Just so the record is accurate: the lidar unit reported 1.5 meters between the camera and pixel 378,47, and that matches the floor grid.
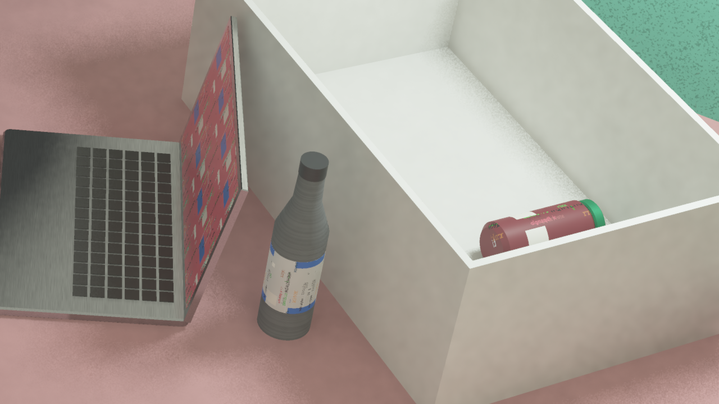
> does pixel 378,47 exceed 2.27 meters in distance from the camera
No
